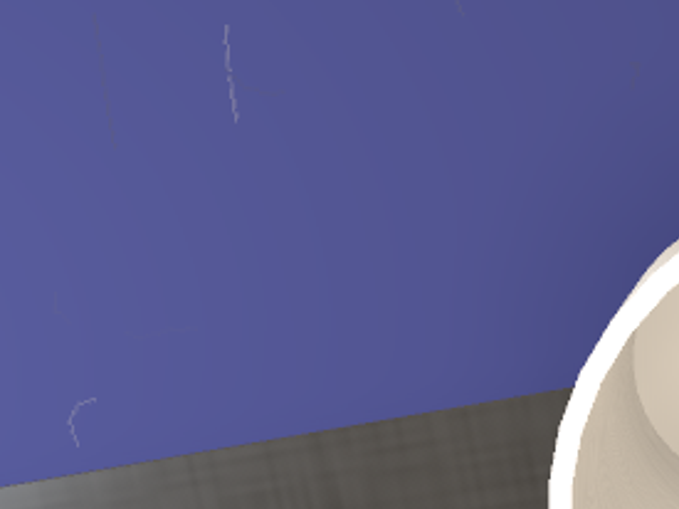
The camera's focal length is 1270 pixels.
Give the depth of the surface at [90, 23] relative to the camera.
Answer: ~294 mm.
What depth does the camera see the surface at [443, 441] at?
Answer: ~289 mm.
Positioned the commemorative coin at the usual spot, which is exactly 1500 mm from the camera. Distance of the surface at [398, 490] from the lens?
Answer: ~292 mm.
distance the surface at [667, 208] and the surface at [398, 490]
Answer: ~88 mm.
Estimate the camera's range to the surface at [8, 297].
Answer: ~305 mm.
